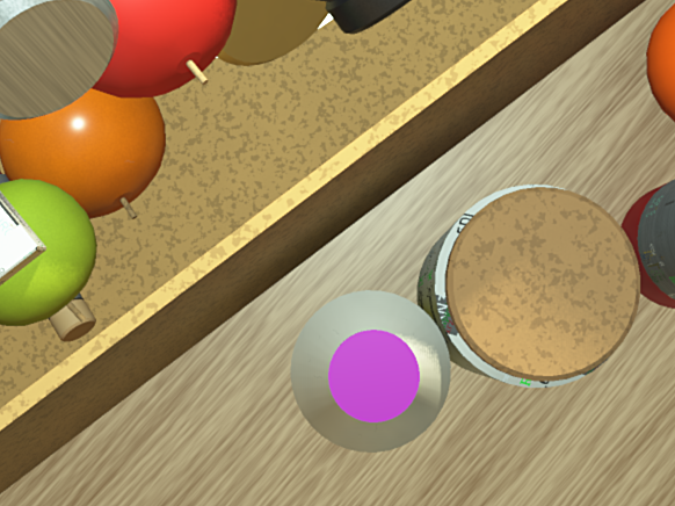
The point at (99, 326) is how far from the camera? 58 cm
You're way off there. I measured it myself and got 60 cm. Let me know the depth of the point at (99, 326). 60 cm
